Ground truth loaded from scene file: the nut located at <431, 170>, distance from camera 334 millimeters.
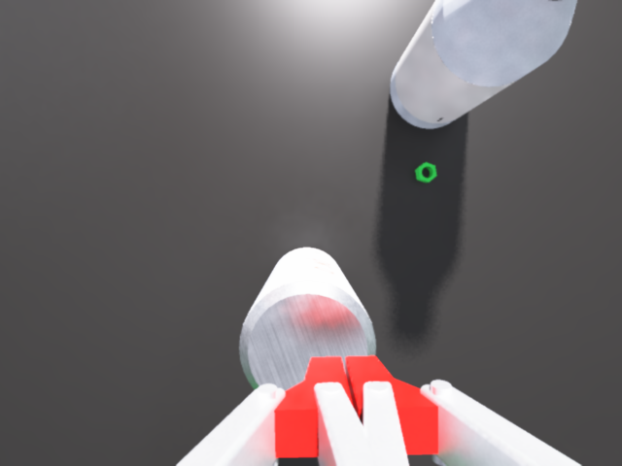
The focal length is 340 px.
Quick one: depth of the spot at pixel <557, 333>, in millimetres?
That's 350 millimeters.
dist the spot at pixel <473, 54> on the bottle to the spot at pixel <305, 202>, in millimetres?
I get 186 millimeters.
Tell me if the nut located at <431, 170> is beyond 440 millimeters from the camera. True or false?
false
